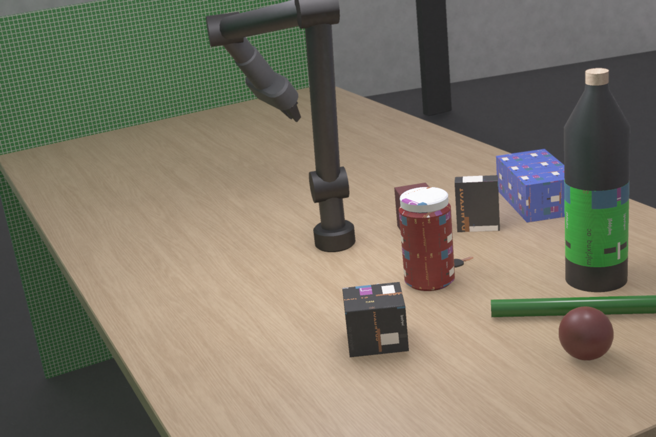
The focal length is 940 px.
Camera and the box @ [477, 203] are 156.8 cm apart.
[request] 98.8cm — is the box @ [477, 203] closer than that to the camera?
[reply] no
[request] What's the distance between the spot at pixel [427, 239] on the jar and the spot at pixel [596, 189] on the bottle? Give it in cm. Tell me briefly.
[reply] Straight line: 24.6cm.
